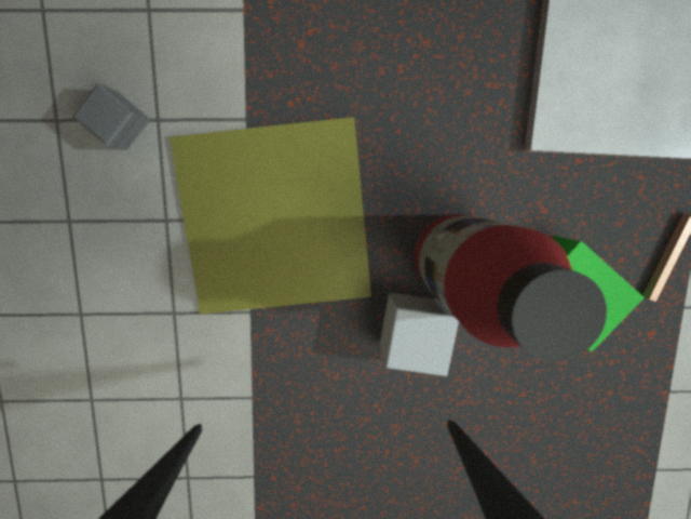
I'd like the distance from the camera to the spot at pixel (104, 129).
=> around 205 mm
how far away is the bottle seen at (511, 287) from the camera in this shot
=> around 133 mm
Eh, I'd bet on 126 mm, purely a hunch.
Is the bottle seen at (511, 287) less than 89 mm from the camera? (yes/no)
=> no
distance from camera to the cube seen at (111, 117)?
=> around 204 mm
